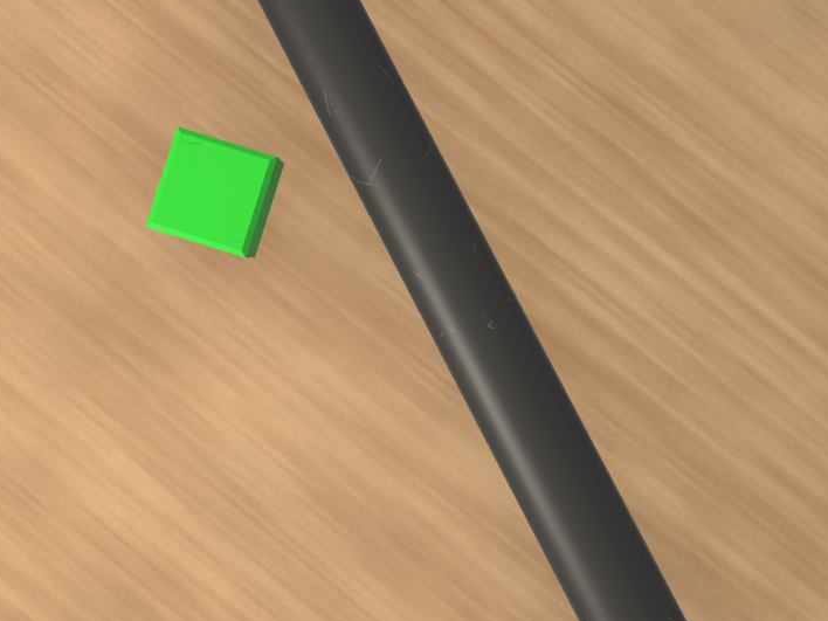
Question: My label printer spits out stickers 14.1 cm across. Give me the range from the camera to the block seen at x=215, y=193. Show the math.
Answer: Real size ≈ 2.9 cm
Endpoints: (162, 176), (269, 209)
Apparent size = √((269 - 162)² + (209 - 176)²) = 112 px
Focal length ≈ 1190 px
Distance from the camera = focal length × real size / apparent size = 1190 × 2.9 / 112 = 30.8 cm
